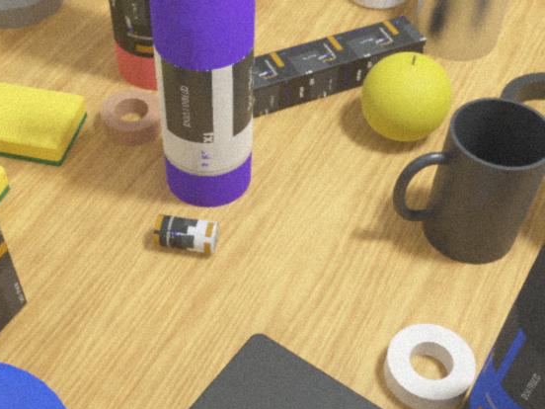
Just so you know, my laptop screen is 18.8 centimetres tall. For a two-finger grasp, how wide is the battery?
2.4 centimetres
